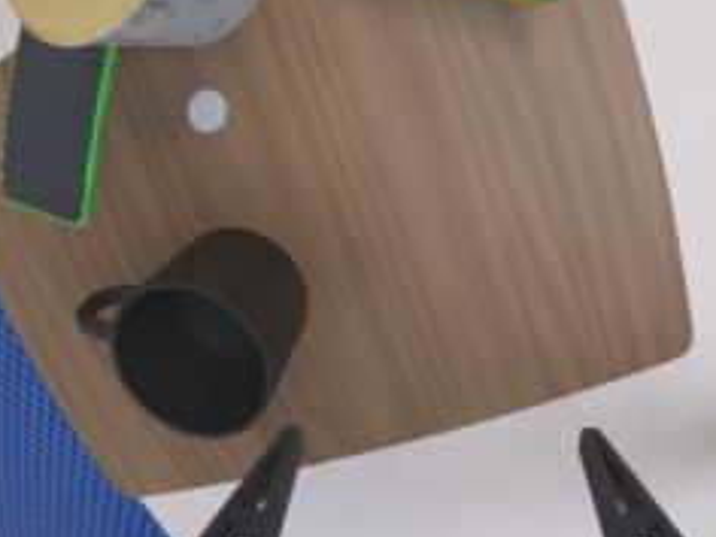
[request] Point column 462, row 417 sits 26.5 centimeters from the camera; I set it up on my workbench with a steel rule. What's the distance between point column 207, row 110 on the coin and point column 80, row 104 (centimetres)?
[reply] ~6.4 centimeters
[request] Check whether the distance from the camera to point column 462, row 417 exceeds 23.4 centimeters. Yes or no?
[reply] yes
